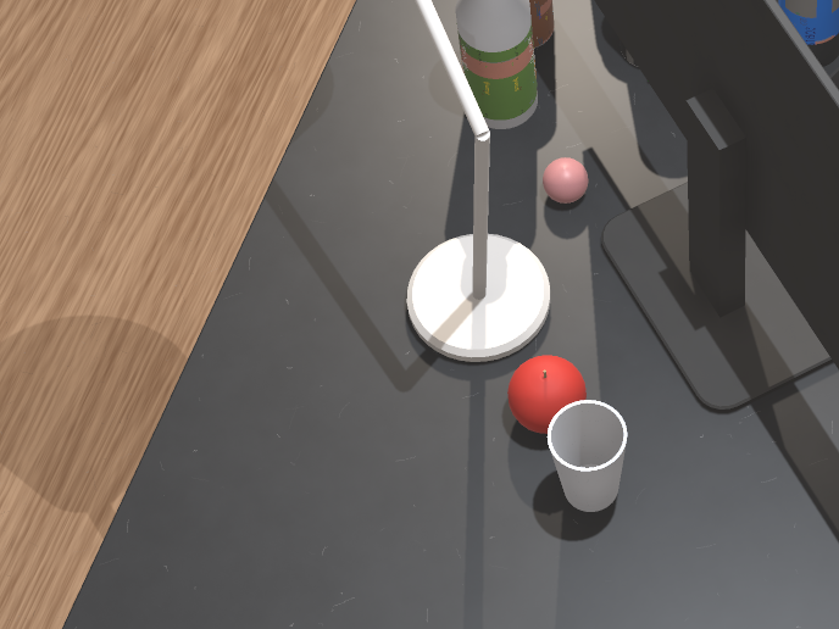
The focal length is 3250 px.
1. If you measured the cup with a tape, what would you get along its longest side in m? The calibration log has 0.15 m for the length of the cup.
0.15 m.
